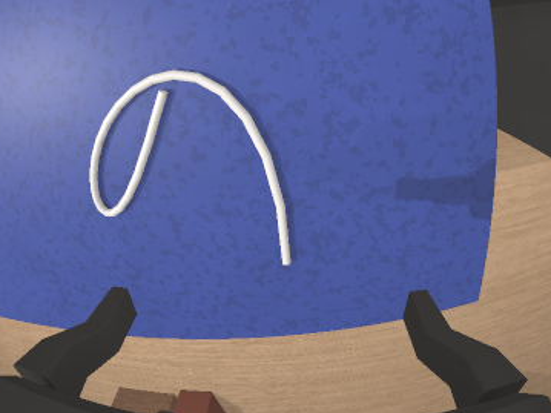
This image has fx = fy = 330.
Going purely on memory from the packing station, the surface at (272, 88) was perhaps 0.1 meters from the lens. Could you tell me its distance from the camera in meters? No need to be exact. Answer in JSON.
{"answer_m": 0.18}

